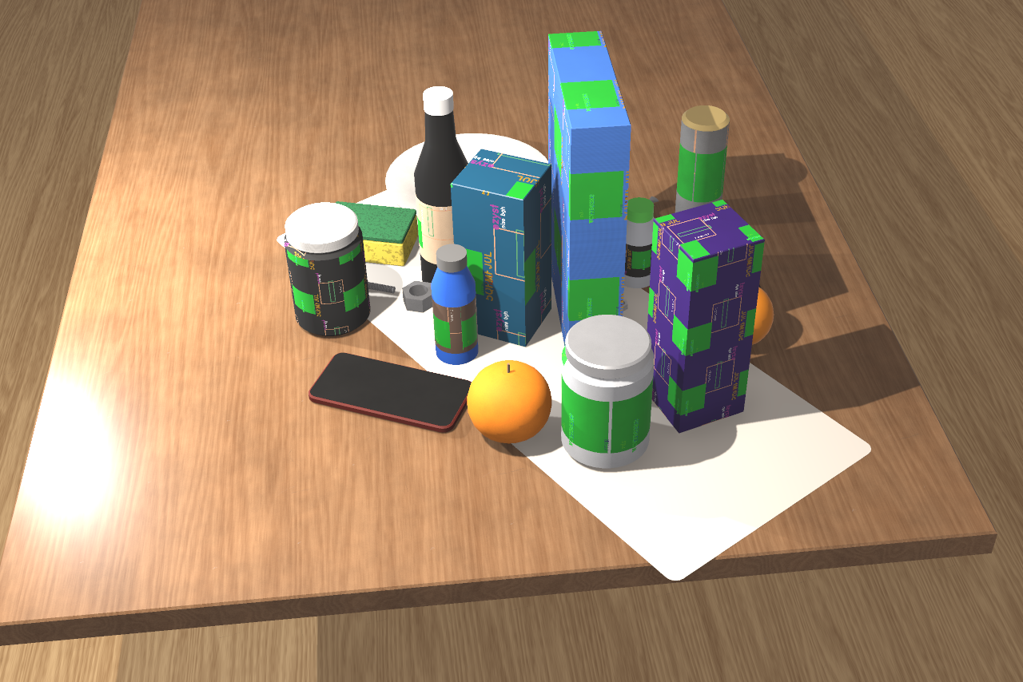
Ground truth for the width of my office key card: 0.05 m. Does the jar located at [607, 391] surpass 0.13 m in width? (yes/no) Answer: no
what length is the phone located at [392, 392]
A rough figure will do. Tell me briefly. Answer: It comes to about 0.15 m.
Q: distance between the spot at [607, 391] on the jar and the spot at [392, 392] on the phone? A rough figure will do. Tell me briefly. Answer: I'd say 0.25 m.
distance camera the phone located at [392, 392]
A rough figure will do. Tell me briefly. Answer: Approximately 1.33 m.
